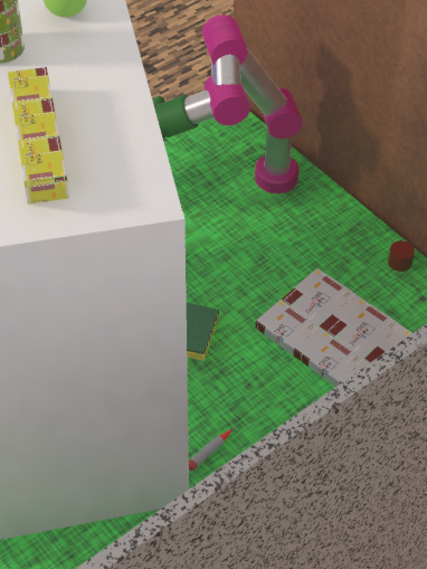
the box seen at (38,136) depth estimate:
143 centimetres
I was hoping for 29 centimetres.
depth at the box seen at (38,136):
143 centimetres
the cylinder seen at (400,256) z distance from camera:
218 centimetres
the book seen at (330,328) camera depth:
210 centimetres
